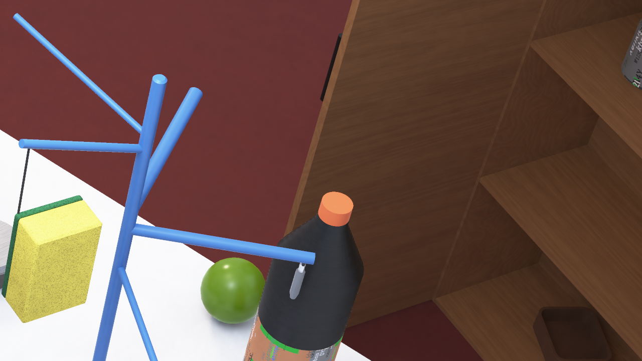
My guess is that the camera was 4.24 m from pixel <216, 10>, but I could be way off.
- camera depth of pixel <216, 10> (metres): 3.74
